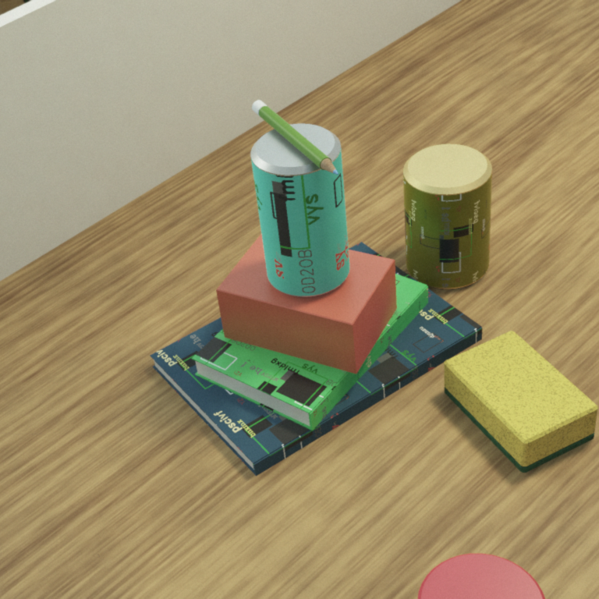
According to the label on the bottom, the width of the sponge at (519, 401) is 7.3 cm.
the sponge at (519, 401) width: 7.3 cm
